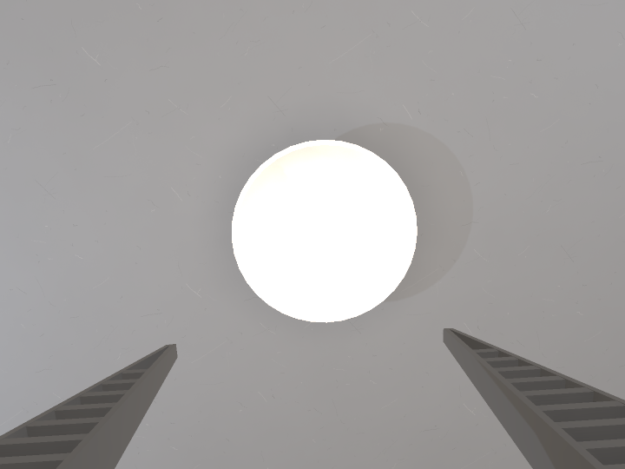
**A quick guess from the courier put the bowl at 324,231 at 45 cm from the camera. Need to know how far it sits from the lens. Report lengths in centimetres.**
24.4 centimetres

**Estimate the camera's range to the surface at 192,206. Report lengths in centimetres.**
24.2 centimetres

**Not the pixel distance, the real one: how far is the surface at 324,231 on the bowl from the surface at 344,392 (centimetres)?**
12.7 centimetres

